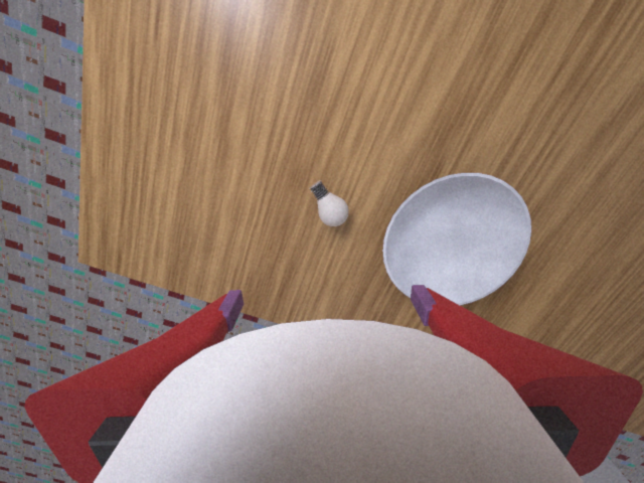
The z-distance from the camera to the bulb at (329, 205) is 292 mm.
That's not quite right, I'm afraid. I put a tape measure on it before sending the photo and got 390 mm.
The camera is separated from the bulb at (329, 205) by 390 mm.
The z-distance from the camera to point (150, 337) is 1766 mm.
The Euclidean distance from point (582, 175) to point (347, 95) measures 374 mm.
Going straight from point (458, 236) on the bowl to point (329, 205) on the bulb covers 224 mm.
